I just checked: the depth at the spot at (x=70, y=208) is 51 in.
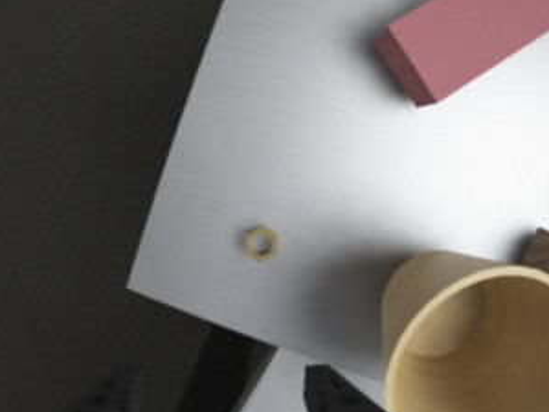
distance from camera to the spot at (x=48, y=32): 48.4 in.
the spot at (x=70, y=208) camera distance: 51 in.
